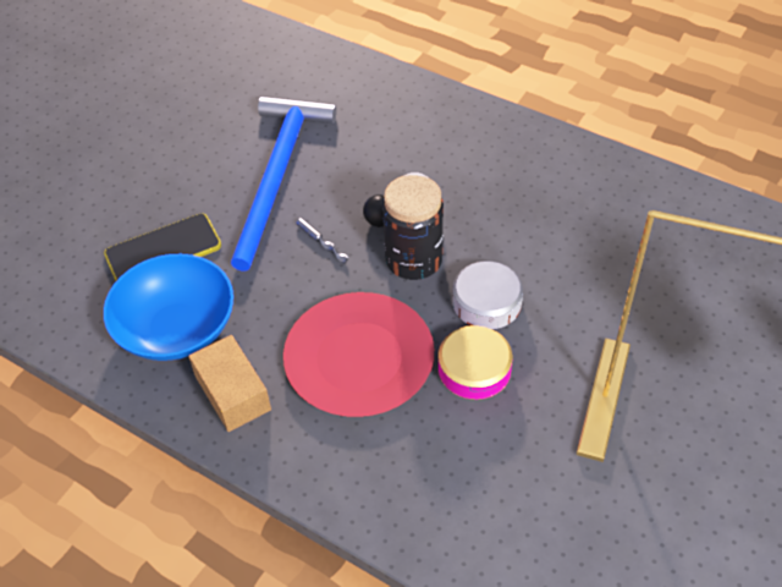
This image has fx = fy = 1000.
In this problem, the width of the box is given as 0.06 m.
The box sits 1.18 m from the camera.
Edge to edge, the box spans 0.06 m.
